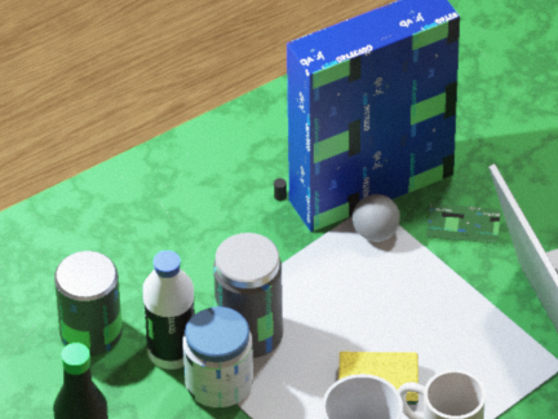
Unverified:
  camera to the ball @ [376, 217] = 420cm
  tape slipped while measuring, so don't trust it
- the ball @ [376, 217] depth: 411cm
